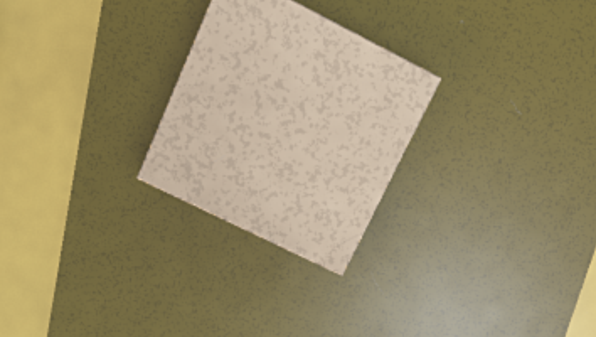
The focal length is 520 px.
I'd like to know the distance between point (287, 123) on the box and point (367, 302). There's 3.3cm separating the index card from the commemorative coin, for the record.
My estimate is 10.8cm.
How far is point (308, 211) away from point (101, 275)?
My estimate is 12.5cm.
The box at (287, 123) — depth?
It's 26.6cm away.
